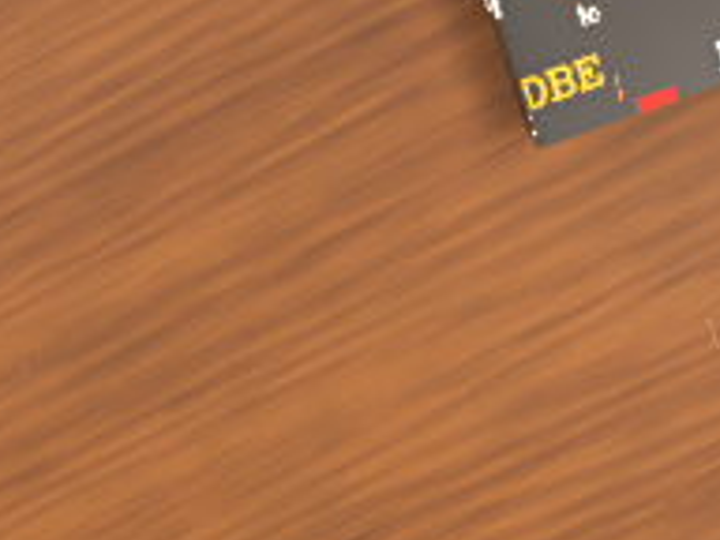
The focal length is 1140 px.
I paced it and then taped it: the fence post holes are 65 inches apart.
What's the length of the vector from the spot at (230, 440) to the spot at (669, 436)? About 4.8 inches
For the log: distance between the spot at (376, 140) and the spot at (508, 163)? About 1.4 inches
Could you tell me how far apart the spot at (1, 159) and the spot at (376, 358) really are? About 4.2 inches
